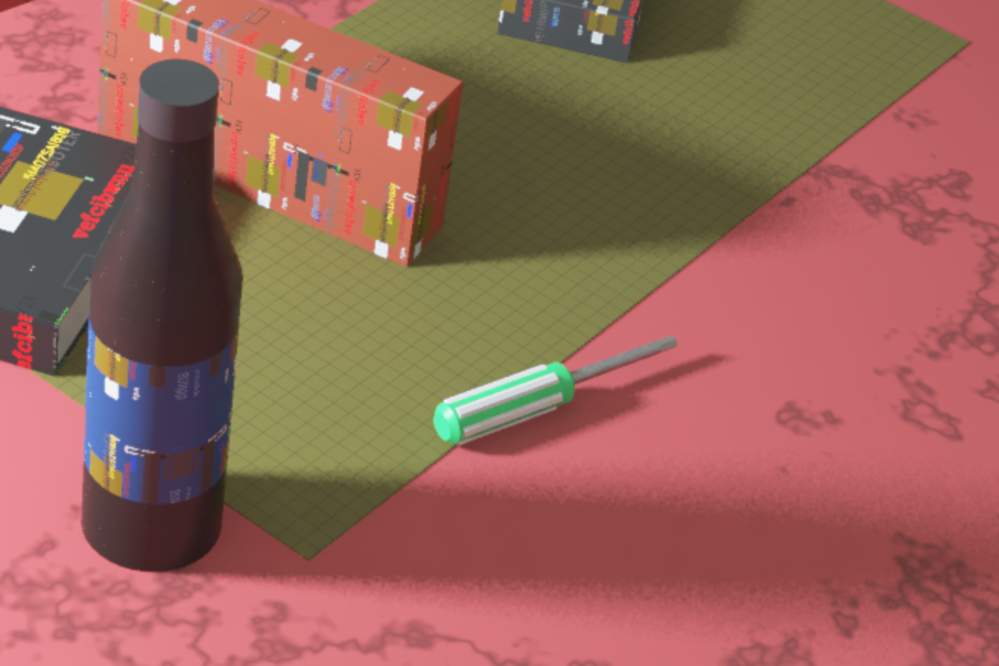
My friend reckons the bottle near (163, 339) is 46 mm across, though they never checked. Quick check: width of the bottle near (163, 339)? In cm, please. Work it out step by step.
Depth ≈ 106.2 cm
Opposite edges: (90, 310), (239, 320)
Apparent span = √((239 − 90)² + (320 − 310)²) = 149 px
Focal length ≈ 2700 px
Actual span = depth × apparent span / focal length = 106.2 × 149 / 2700 = 5.9 cm
